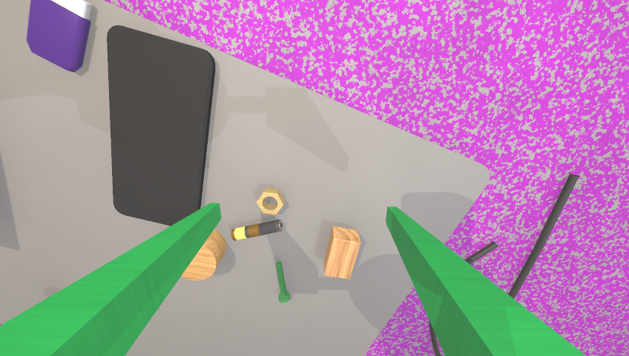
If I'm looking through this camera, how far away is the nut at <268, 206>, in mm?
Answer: 206
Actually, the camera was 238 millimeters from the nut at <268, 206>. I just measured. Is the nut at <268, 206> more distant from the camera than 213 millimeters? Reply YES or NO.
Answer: YES.
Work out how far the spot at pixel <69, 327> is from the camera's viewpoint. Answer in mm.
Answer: 76
